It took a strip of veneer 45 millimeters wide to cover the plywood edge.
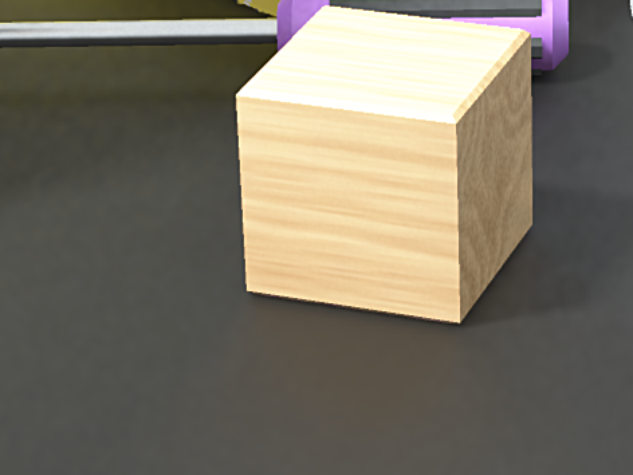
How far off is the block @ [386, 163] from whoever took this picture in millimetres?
520 millimeters.
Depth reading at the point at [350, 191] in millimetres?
524 millimeters.
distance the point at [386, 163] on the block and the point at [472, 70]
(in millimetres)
22 millimeters.
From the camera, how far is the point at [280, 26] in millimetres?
612 millimeters.
